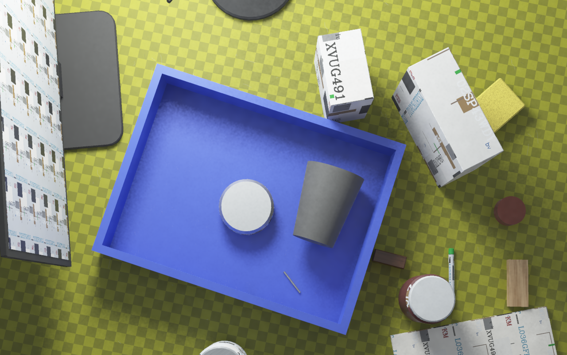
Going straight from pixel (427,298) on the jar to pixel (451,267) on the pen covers 0.13 m.
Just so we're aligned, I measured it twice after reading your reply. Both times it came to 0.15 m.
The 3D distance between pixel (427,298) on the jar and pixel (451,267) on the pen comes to 0.15 m.
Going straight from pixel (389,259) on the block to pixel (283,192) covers 0.22 m.
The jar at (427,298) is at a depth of 1.69 m.
